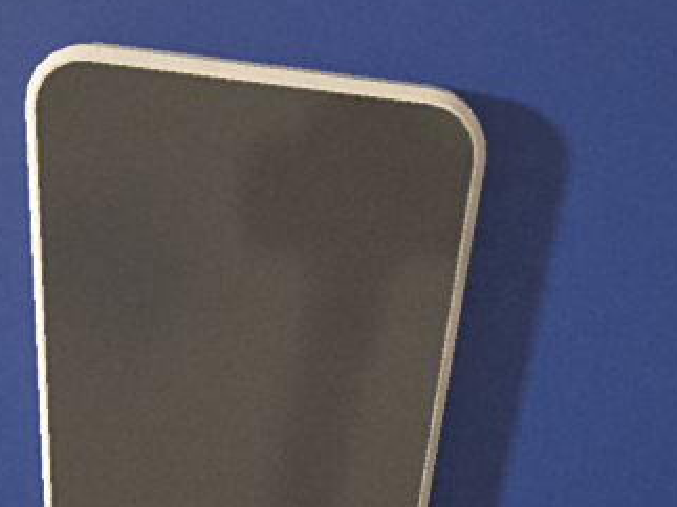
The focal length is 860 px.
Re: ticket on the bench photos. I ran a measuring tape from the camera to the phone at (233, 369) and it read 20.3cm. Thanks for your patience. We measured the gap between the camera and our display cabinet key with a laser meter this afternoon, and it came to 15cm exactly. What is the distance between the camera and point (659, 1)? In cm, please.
18.3
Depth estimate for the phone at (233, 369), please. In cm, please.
20.3
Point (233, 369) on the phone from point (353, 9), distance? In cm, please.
8.5
